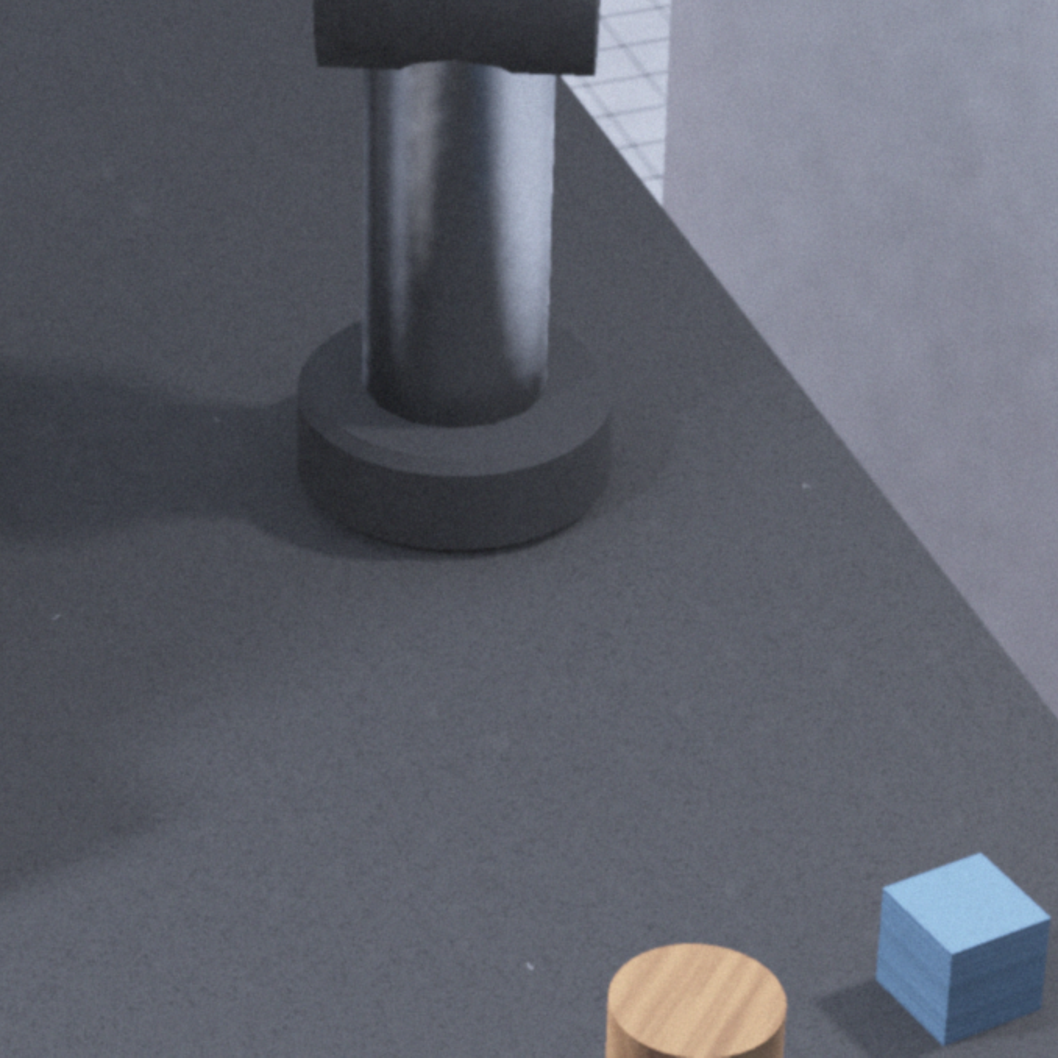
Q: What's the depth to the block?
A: about 1.26 m
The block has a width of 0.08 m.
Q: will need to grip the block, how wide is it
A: 0.08 m
